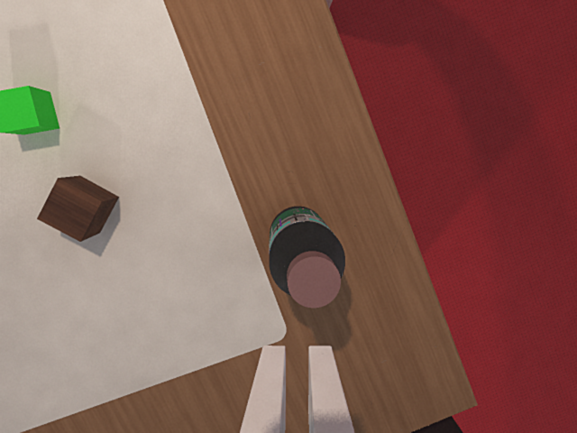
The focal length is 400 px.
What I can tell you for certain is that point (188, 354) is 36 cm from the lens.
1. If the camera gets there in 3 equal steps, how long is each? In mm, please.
That comes to 120mm.
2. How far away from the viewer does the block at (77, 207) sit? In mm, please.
Depth: 301mm.
